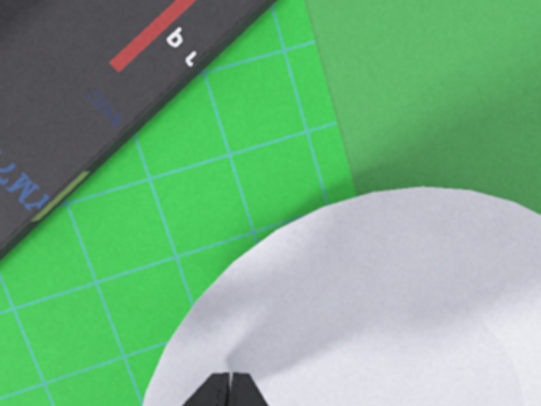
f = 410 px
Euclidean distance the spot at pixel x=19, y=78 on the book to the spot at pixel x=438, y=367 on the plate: 18.5 cm
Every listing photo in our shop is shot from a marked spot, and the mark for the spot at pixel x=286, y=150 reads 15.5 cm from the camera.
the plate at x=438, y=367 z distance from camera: 16.5 cm
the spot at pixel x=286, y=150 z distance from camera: 15.5 cm
